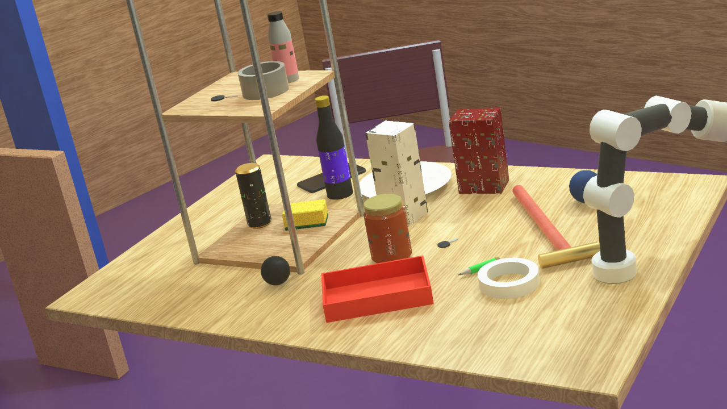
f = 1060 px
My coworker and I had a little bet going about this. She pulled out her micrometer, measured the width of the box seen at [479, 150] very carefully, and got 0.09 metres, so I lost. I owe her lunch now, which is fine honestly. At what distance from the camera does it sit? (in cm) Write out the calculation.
Real size ≈ 9.0 cm (given)
Edge pixels: (453, 154), (505, 148)
Size in pixels = √((505 - 453)² + (154 - 148)²) = 52 px
Depth = focal length × real size / size in pixels = 1060 × 9.0 / 52 = 183.5 cm
